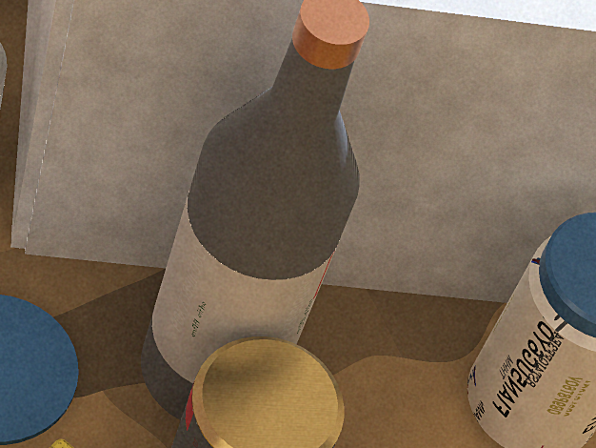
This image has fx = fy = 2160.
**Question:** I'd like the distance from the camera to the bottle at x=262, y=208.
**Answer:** 98 centimeters.

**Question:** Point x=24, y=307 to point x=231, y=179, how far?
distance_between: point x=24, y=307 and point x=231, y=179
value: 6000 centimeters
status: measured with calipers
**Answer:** I think there's been a mix-up: it looks like 21.5 centimeters, not 6000 centimeters.

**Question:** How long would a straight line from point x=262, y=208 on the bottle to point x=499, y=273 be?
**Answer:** 25.4 centimeters.

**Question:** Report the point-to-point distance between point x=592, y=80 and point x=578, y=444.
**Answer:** 21.8 centimeters.

